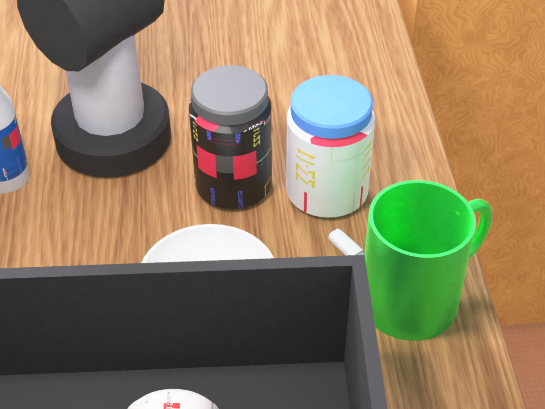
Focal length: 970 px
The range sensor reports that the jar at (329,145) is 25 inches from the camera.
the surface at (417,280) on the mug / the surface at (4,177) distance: 12.2 inches
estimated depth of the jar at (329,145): 25 inches
